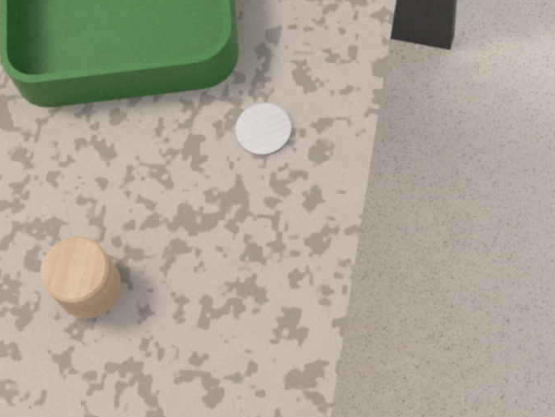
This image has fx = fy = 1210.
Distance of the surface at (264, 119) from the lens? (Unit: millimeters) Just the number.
523
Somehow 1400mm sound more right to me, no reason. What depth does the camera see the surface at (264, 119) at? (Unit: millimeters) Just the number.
523
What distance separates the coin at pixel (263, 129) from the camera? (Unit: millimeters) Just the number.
521
